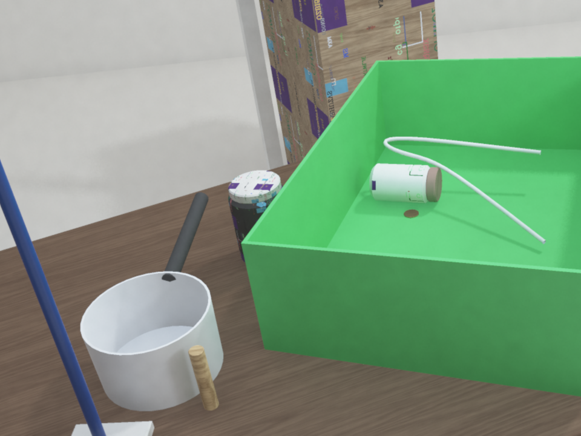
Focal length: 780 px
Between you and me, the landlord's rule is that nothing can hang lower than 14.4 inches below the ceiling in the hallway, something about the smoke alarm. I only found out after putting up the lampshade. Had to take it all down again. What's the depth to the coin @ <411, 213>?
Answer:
The depth is 49.6 inches.
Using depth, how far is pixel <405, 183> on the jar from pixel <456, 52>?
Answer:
They're about 109.4 inches apart.
